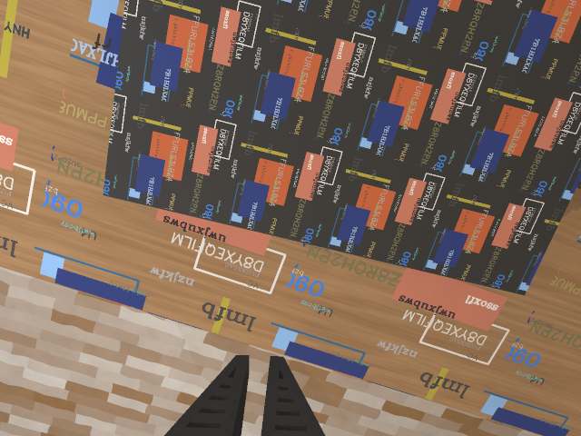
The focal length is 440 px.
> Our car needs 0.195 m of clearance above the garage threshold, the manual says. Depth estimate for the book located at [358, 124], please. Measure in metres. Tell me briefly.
Around 0.214 m.
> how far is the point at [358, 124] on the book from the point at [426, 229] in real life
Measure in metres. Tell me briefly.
About 0.067 m, straight-line.
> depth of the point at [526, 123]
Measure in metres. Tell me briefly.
About 0.213 m.
